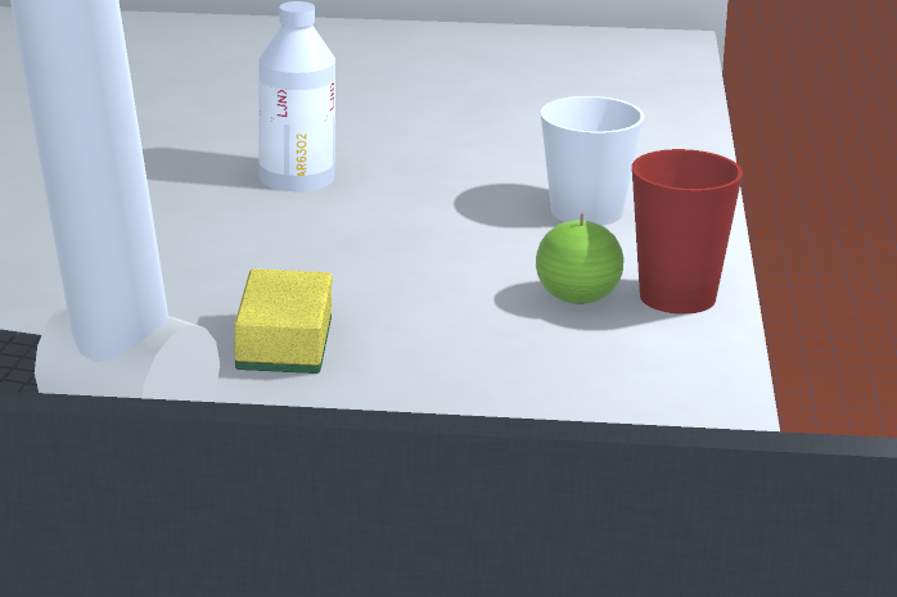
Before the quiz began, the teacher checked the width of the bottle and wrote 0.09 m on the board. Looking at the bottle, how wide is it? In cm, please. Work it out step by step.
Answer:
Actual span ≈ 9.0 cm (given)
No estimate is needed, so the answer is 9.0 cm.
